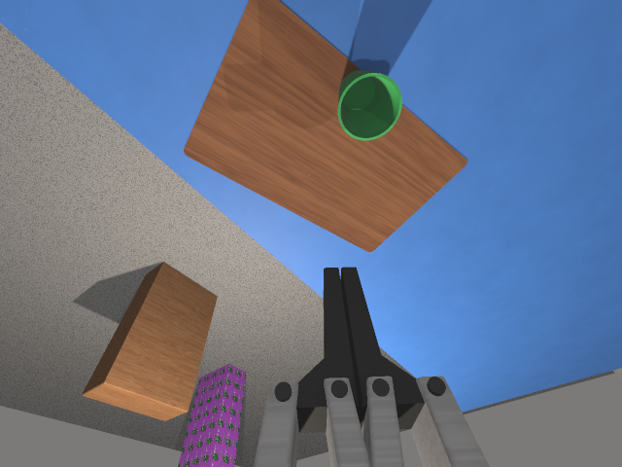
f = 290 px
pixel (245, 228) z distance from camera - 52 centimeters.
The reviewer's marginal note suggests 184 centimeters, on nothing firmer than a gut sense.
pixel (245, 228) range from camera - 52 centimeters.
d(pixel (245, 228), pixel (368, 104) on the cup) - 29 centimeters.
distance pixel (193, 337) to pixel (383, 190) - 166 centimeters.
